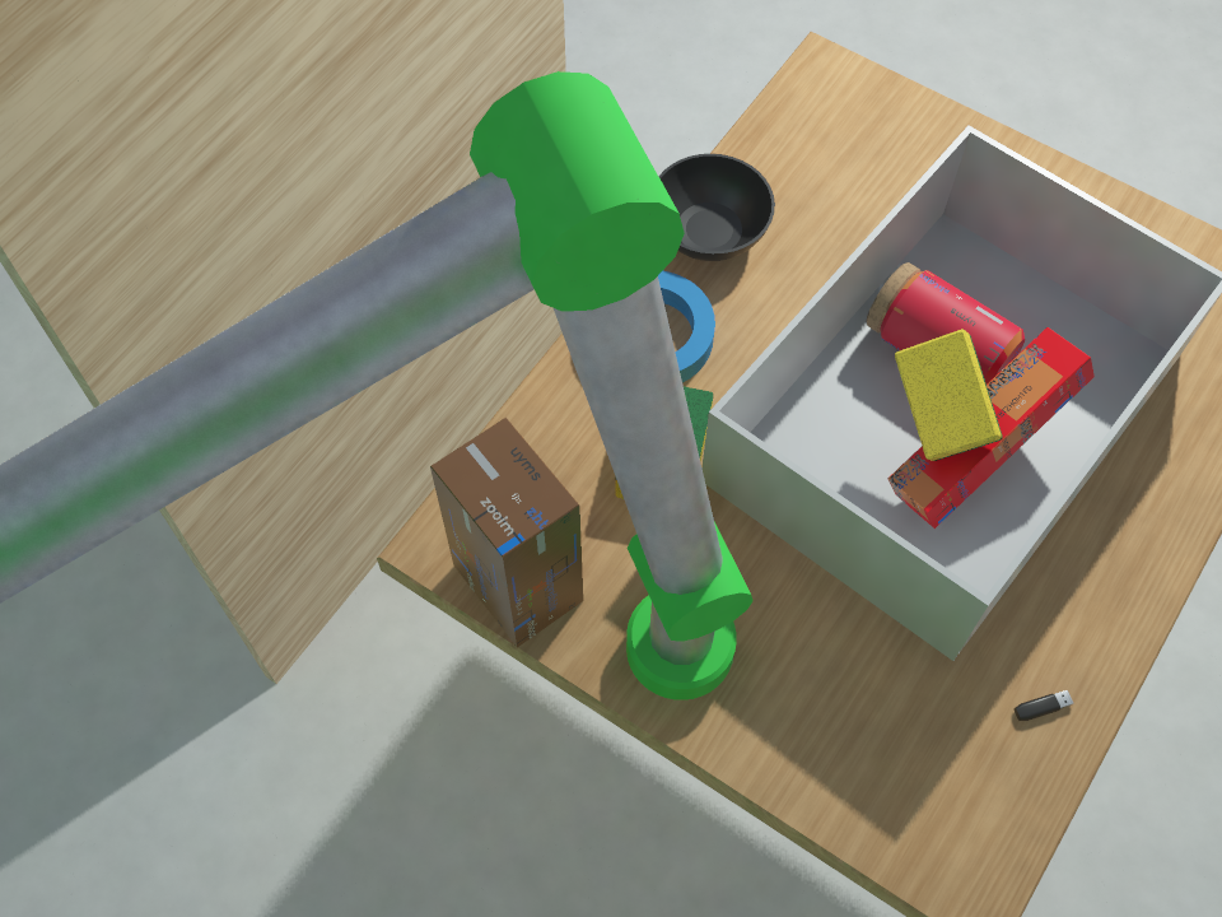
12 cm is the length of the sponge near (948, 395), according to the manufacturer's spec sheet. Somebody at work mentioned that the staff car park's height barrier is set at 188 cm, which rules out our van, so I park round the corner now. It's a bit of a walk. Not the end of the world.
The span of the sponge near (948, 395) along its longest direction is 12 cm.
